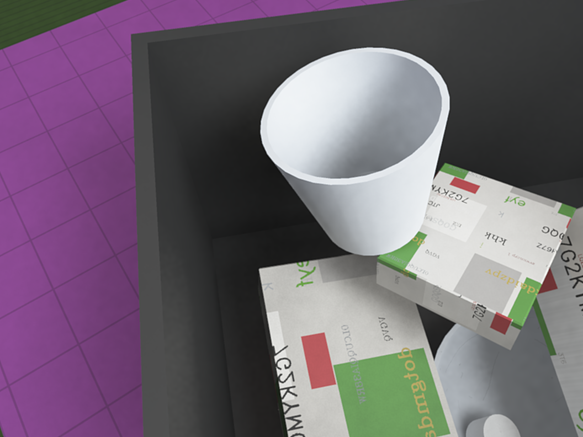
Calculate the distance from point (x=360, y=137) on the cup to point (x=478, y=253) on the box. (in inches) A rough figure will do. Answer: 4 inches.
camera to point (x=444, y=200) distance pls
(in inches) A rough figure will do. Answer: 11 inches.
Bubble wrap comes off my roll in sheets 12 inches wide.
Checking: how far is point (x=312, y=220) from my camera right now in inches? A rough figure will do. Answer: 17 inches.
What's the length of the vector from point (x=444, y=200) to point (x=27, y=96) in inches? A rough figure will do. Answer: 18 inches.
